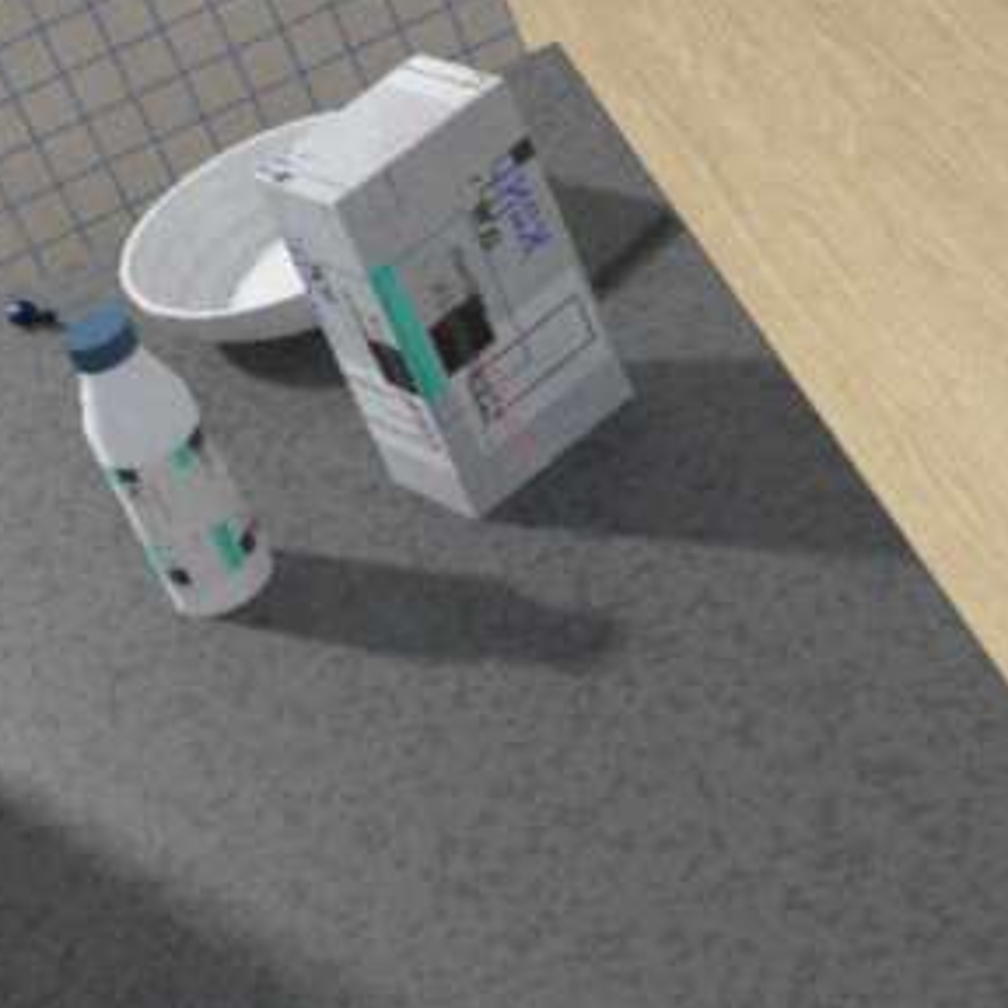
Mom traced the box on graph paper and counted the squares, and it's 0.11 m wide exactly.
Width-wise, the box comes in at 0.11 m.
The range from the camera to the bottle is 1.24 m.
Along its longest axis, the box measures 0.18 m.
